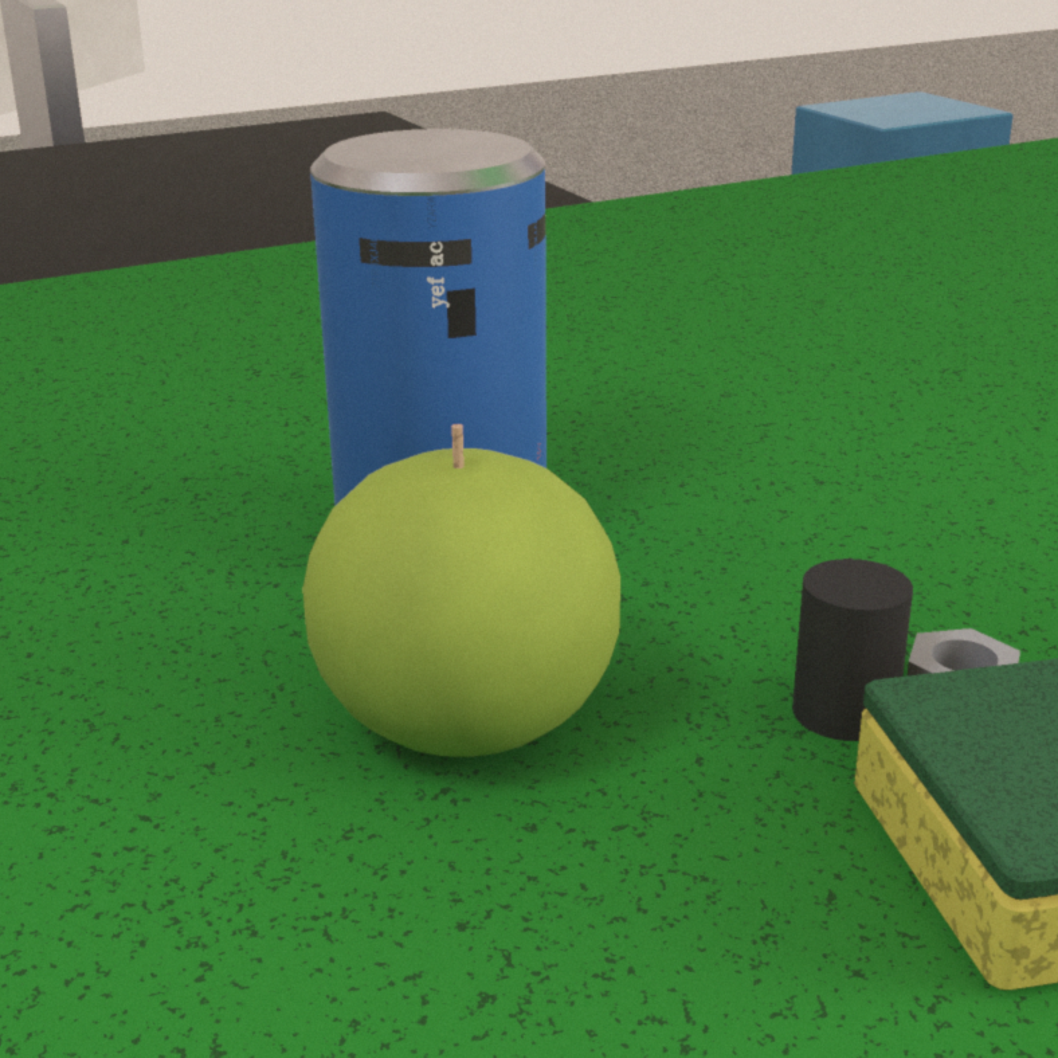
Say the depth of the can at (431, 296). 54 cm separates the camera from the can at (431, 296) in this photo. 54 cm
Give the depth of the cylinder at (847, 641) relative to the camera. 47.8 cm
